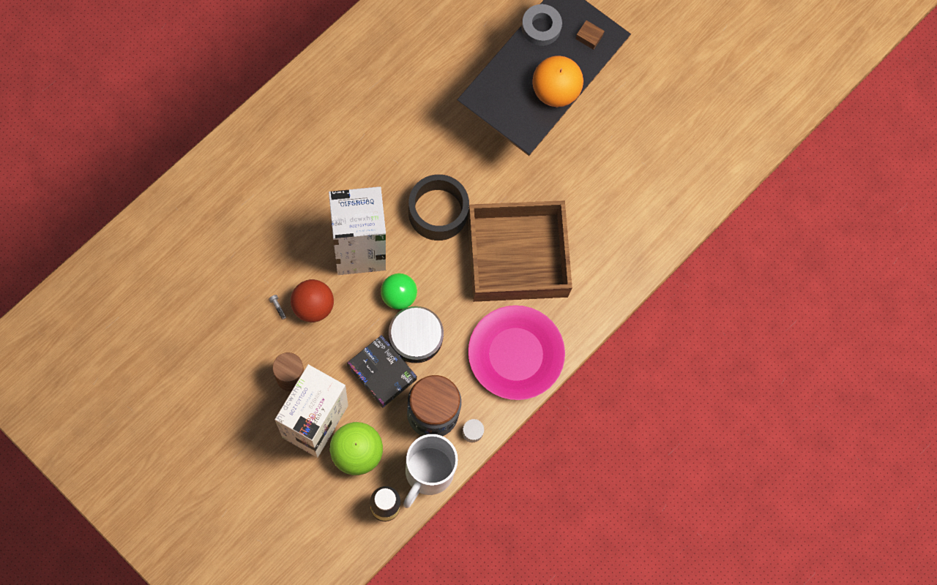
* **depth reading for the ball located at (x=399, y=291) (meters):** 2.21
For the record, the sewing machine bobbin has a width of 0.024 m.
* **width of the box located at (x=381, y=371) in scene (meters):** 0.09
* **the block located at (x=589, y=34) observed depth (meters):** 2.23
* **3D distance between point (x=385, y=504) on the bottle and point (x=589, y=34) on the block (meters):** 0.79
